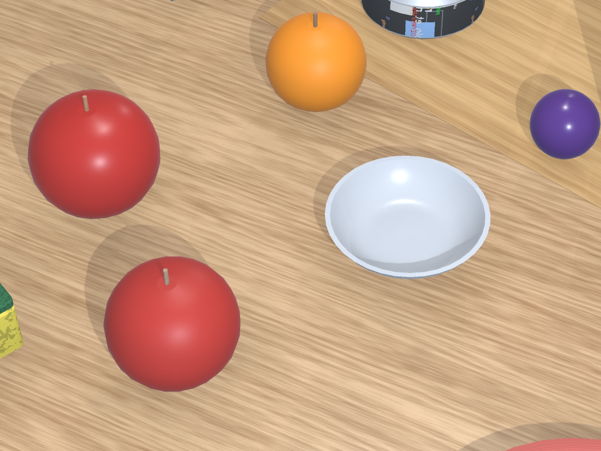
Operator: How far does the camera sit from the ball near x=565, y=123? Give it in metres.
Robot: 0.886 meters
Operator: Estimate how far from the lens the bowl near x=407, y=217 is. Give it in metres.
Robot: 0.882 meters
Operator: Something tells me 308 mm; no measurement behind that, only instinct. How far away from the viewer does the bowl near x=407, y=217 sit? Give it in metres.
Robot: 0.882 meters
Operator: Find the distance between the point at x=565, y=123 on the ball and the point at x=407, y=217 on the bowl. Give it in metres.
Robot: 0.11 meters
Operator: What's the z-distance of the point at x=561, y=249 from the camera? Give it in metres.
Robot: 0.868 meters
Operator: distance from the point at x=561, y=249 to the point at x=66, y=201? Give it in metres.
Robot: 0.288 meters
